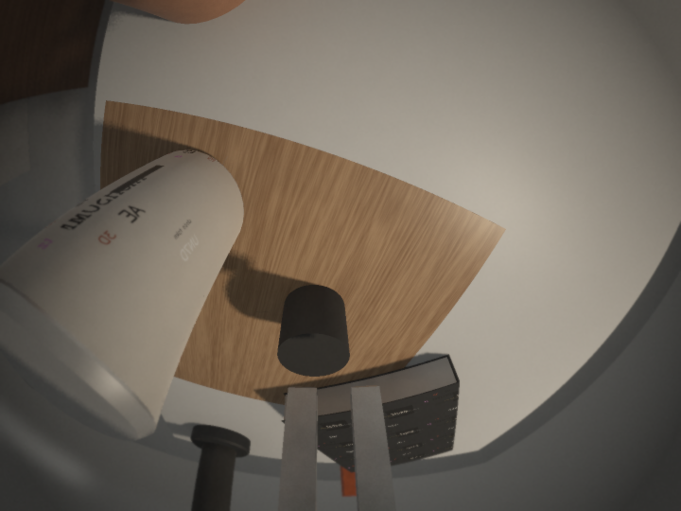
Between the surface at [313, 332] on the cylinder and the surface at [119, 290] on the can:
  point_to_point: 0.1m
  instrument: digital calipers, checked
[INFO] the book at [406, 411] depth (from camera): 0.213m.
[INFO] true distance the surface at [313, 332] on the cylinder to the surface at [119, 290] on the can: 0.1m.
